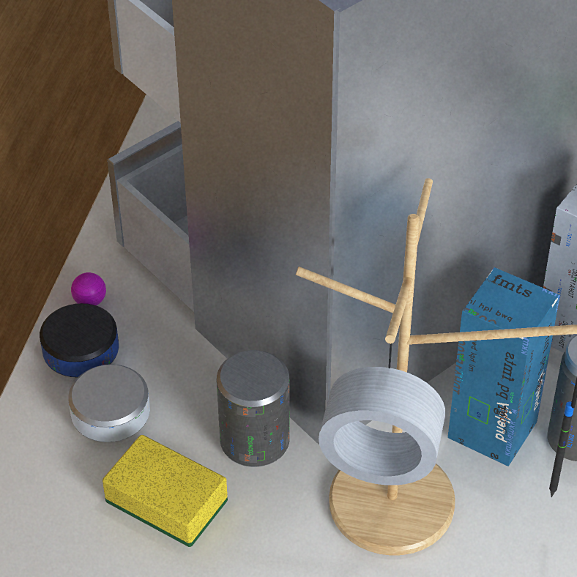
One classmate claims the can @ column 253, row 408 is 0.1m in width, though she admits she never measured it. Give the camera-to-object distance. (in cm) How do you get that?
True size ≈ 7.3 cm
Opposite edges: (218, 409), (289, 407)
Apparent size = sqrt((289 - 218)^2 + (409 - 407)^2) = 71 px
Focal length ≈ 1610 px
Depth = focal length * true size / apparent size = 1610 * 7.3 / 71 = 165.5 cm
